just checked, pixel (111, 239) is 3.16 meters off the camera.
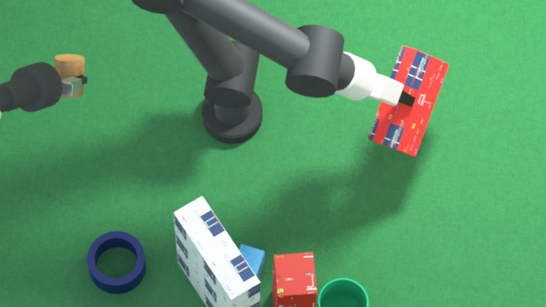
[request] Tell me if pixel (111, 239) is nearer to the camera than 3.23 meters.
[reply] Yes.
